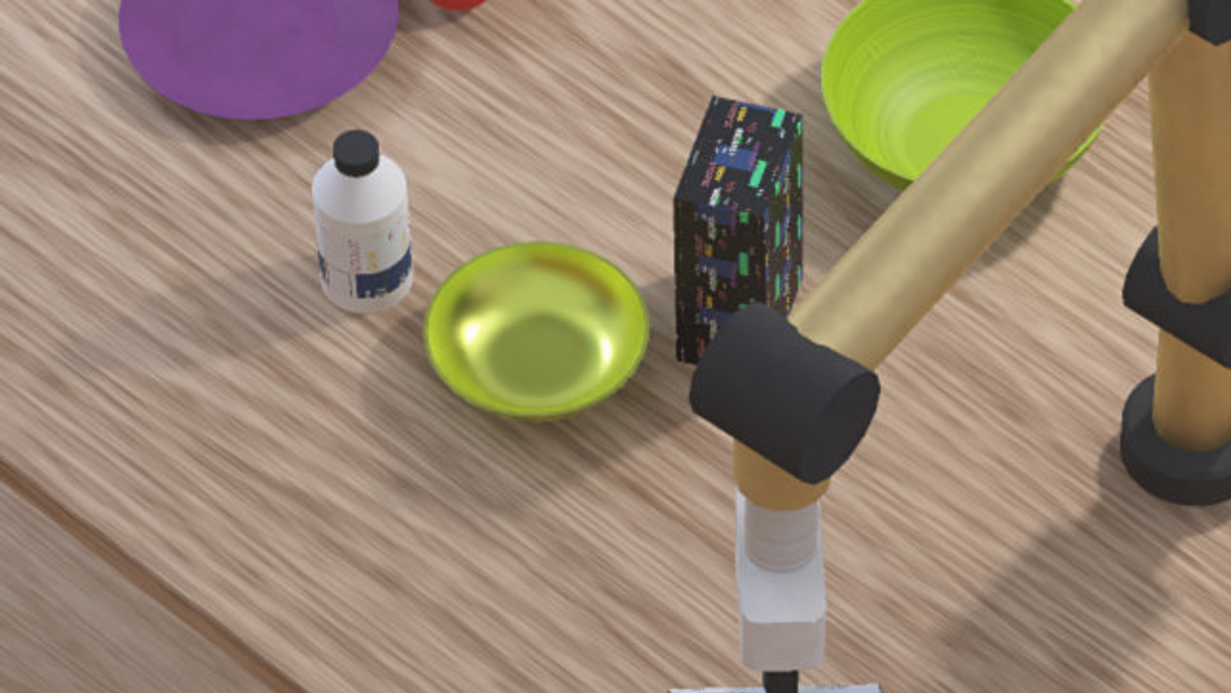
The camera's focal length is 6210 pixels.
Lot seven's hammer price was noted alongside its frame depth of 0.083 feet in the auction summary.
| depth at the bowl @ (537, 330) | 13.4 feet |
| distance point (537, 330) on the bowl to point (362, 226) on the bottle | 0.5 feet |
